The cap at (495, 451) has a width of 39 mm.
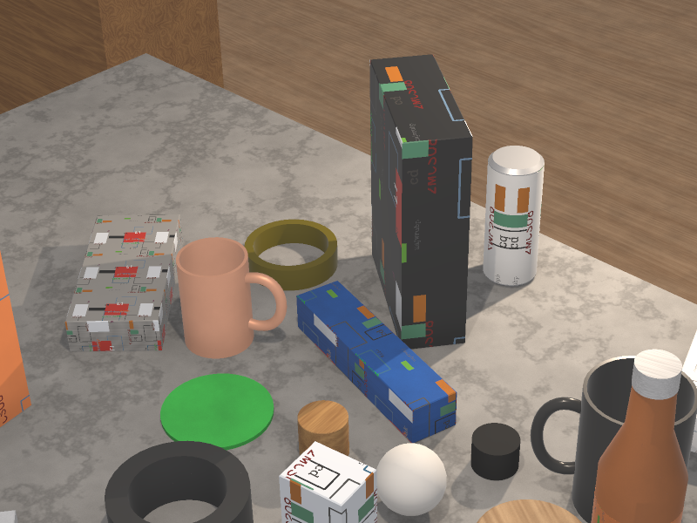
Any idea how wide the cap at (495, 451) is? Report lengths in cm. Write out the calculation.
Actual size = 3.9 cm (as stated)
So the width is 3.9 cm.
